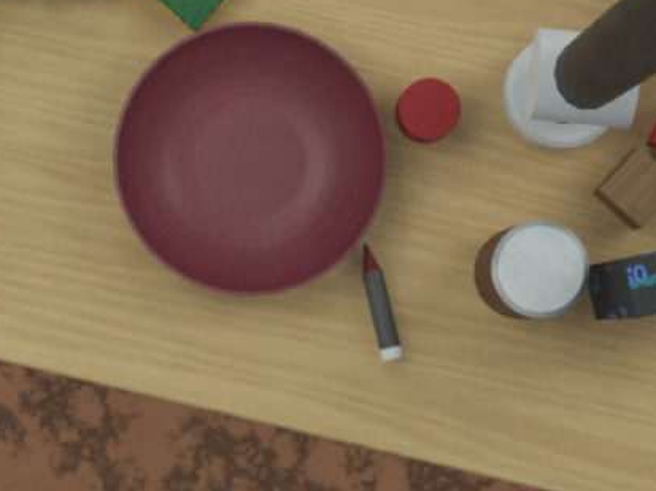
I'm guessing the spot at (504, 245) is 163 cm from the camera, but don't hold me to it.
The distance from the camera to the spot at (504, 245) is 174 cm.
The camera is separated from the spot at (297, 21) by 186 cm.
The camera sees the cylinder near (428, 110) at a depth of 182 cm.
